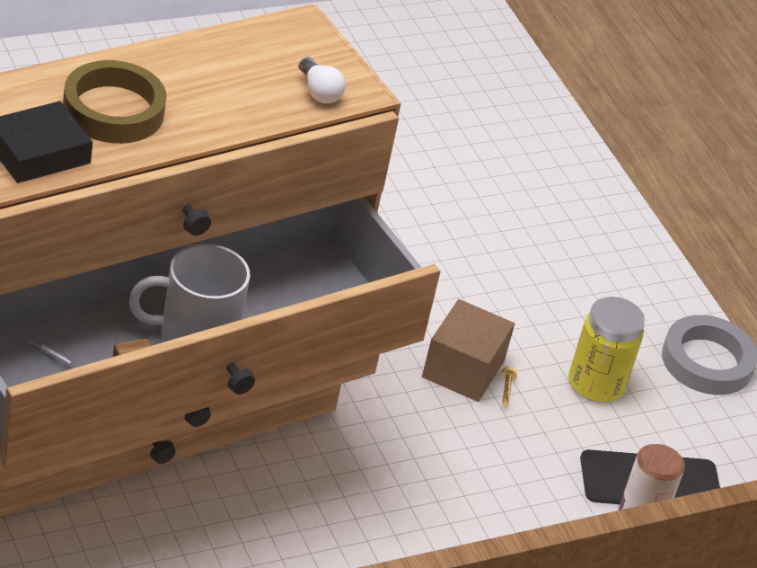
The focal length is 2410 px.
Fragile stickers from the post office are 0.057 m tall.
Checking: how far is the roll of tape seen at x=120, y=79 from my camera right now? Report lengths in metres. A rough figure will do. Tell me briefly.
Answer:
Measured from the camera, the roll of tape seen at x=120, y=79 is 2.4 m away.
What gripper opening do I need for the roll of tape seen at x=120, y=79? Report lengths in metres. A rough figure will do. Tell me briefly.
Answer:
In reality, the roll of tape seen at x=120, y=79 is 0.1 m wide.
